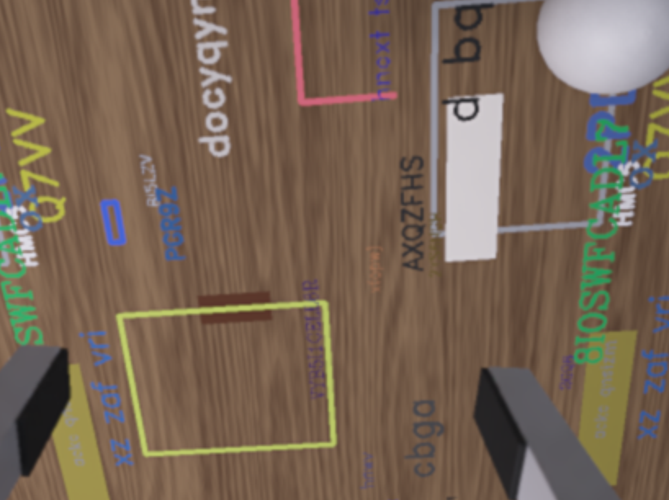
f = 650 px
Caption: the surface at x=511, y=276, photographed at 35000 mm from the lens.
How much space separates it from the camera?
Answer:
About 248 mm, going by the photo. Is 35000 mm a typo?
